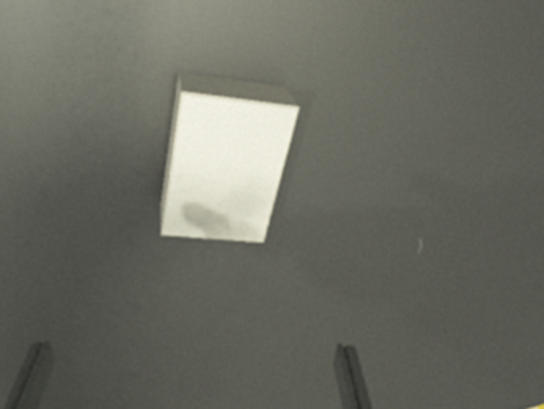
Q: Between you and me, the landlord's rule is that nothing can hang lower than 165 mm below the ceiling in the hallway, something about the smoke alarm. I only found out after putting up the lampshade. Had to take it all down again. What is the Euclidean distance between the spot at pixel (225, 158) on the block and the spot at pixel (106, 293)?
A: 134 mm
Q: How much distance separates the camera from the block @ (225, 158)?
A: 226 mm
